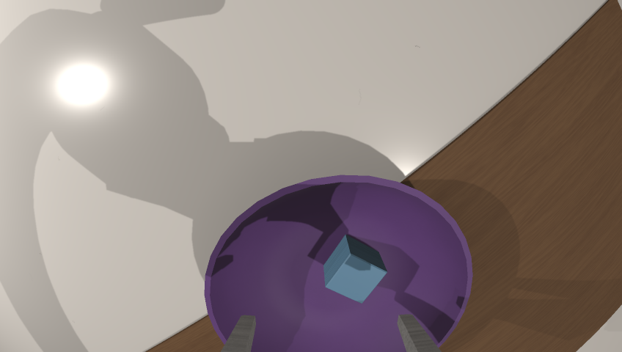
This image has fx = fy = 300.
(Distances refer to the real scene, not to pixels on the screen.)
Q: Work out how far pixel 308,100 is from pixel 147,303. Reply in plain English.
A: 7.3 inches
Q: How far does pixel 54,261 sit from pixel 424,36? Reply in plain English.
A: roughly 12.6 inches
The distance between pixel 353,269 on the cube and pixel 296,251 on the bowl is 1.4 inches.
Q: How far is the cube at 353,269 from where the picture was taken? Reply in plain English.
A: The depth is 5.4 inches.
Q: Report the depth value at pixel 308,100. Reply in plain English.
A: The depth is 5.7 inches.
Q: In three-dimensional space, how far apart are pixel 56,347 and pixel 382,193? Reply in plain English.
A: It comes to 13.9 inches.
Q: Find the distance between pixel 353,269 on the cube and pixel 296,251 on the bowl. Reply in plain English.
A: The stated value is 1.4 inches.
